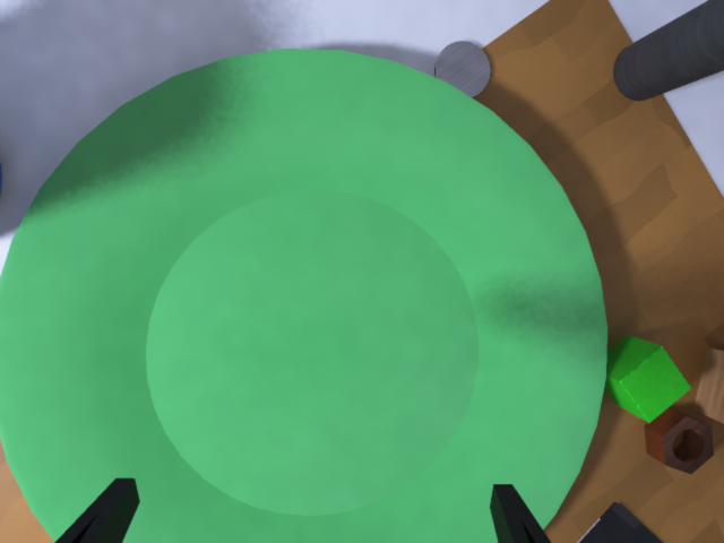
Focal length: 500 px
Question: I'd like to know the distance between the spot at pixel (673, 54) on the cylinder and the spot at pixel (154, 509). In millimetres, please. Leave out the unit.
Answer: 286

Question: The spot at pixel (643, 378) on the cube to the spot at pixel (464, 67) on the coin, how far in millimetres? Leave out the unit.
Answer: 160

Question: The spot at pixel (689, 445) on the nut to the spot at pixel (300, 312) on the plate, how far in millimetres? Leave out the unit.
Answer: 205

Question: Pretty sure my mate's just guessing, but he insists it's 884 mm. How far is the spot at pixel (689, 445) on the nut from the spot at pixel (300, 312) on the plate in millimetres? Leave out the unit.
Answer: 205

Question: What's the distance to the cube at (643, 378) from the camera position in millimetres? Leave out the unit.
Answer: 224

